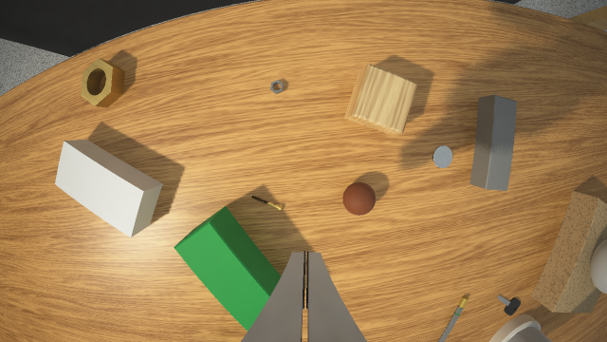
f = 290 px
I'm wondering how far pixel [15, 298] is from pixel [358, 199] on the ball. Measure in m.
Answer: 0.536 m
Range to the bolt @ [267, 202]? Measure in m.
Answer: Looks like 0.231 m.
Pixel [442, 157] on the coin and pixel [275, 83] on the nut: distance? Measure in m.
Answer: Roughly 0.155 m in a straight line.
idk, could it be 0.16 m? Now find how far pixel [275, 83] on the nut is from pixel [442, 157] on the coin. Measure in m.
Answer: It's about 0.155 m.
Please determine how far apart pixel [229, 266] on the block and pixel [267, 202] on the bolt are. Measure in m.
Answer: I'd say 0.062 m.
